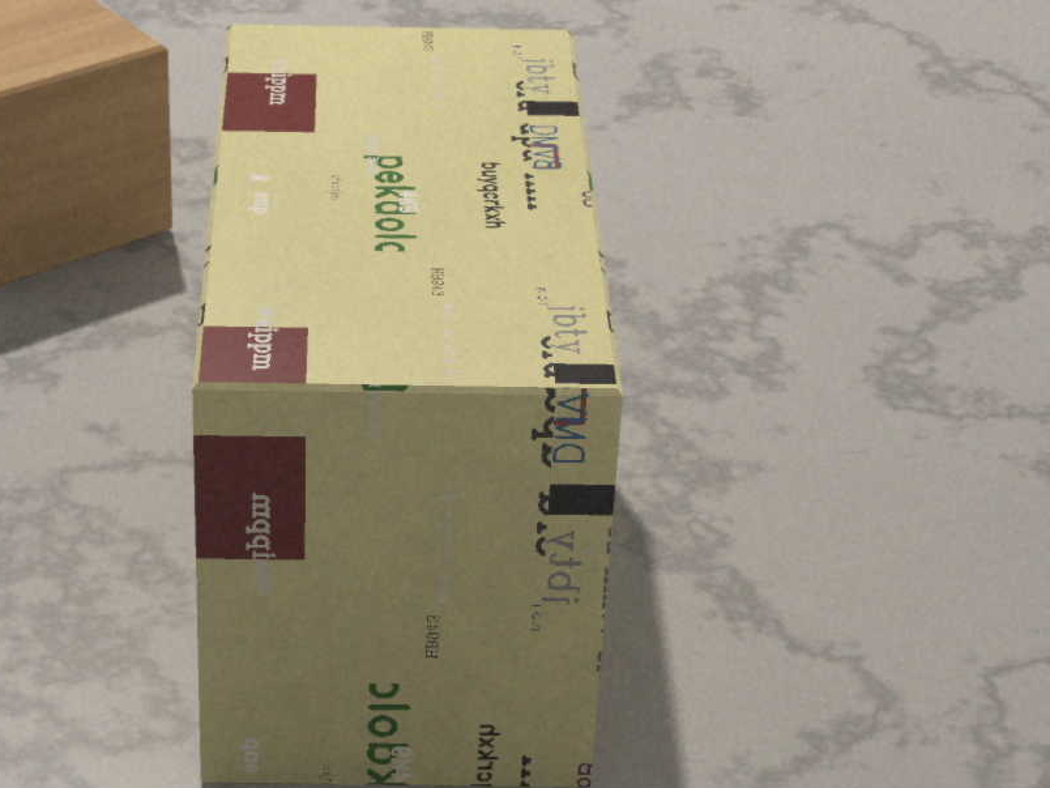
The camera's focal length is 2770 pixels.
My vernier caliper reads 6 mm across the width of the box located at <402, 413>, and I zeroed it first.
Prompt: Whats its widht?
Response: That 6 mm doesn't fit this picture. I'd estimate 6 cm.

